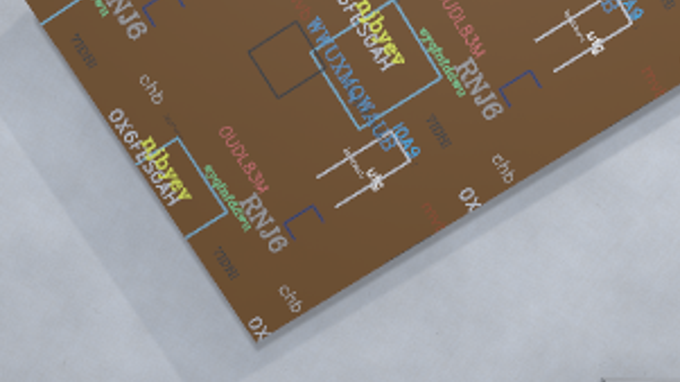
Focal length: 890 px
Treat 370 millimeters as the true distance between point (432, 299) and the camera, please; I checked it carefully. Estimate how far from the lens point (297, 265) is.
The camera is 349 millimeters from point (297, 265).
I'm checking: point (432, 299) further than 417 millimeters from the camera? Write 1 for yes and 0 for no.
0
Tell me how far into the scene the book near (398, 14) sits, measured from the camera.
331 millimeters from the camera.
